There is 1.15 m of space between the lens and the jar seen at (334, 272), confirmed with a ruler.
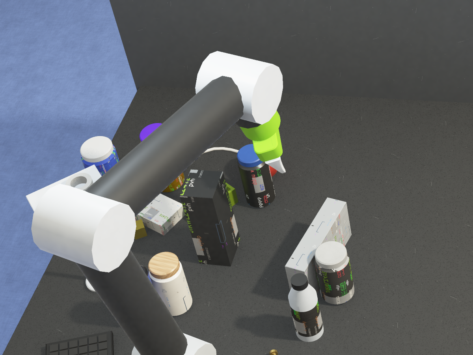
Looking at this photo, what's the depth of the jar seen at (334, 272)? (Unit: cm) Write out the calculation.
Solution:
Distance from the camera ≈ 115.0 cm (your figure)
Answer: 115.0 cm
